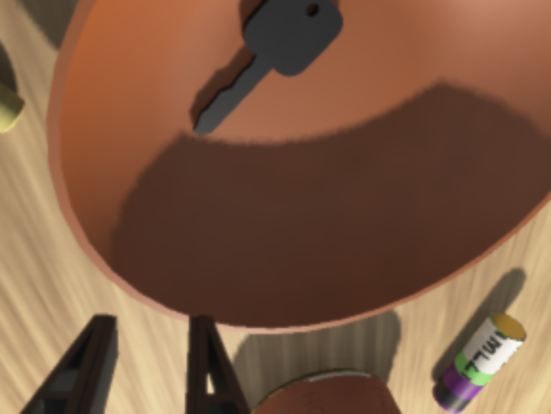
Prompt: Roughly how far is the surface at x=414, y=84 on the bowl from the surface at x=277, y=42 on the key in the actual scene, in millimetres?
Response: About 54 millimeters

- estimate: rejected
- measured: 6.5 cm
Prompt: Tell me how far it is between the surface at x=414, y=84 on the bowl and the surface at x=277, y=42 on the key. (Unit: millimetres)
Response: 65 millimeters

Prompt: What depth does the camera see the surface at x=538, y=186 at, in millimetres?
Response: About 221 millimeters

